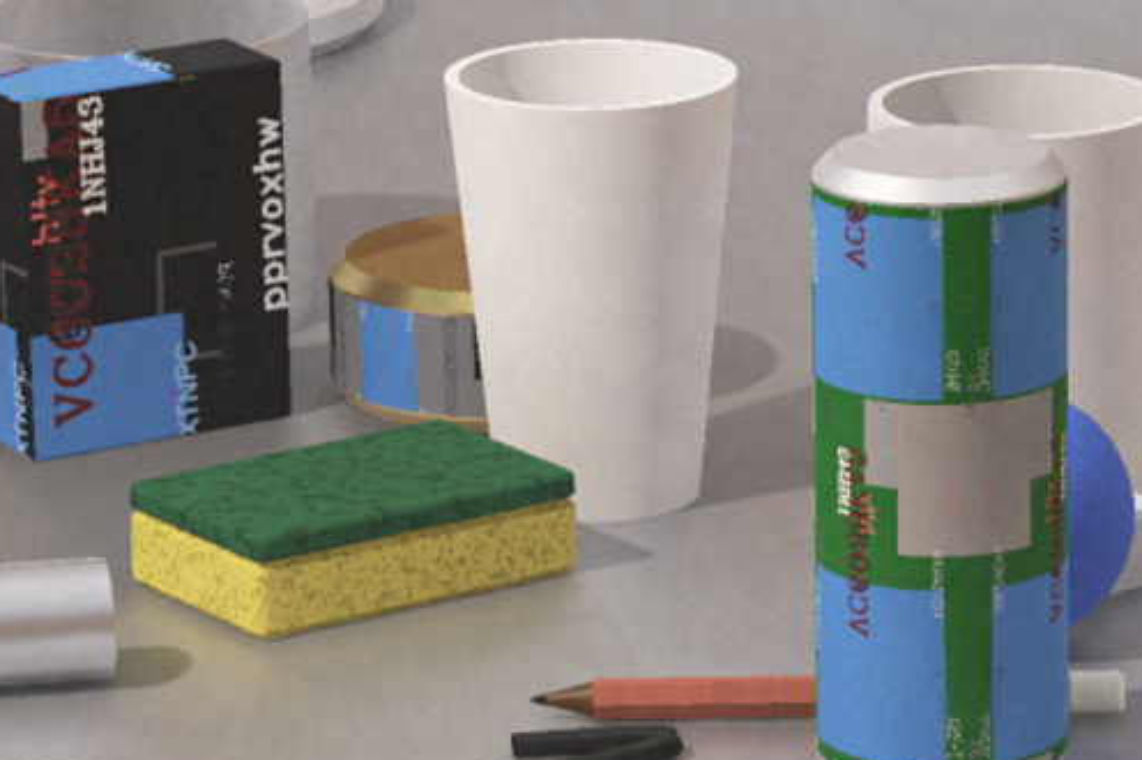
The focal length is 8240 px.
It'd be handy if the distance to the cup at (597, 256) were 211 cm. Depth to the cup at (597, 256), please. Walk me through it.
Physical span ≈ 11.5 cm
Opposite edges: (590, 40), (590, 521)
Span in pixels = 521 - 40 = 481 px
Distance = focal length * physical span / span in pixels = 8240 * 11.5 / 481 = 197.0 cm
